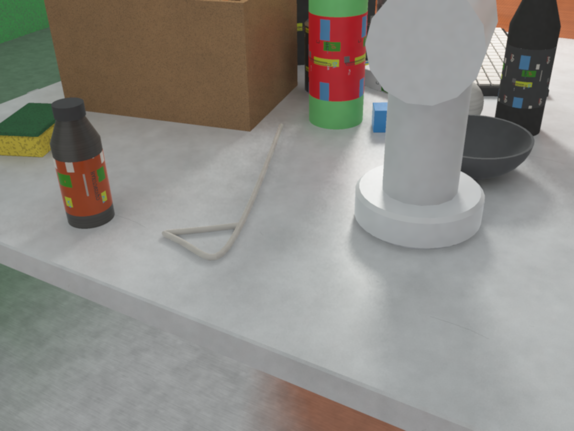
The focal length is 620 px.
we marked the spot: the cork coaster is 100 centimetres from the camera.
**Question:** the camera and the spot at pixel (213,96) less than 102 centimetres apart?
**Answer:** Yes.

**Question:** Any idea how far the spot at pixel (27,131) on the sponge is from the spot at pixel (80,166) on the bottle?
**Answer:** Approximately 21.9 centimetres.

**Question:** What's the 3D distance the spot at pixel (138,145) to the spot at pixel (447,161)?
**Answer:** Approximately 42.2 centimetres.

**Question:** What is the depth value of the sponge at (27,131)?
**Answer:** Approximately 77.7 centimetres.

